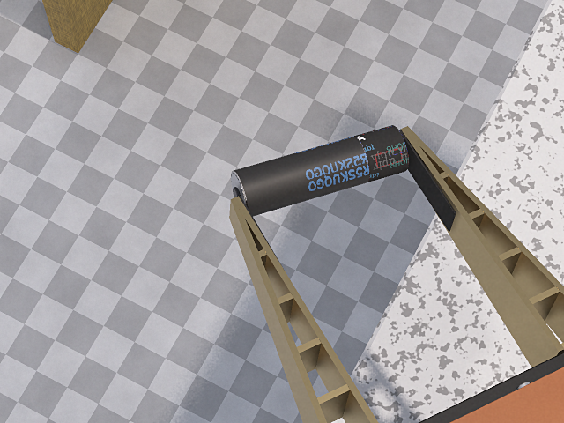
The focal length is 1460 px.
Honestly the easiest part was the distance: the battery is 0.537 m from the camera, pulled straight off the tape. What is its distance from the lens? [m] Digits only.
0.537

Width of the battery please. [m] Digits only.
0.018

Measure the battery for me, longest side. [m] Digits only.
0.067

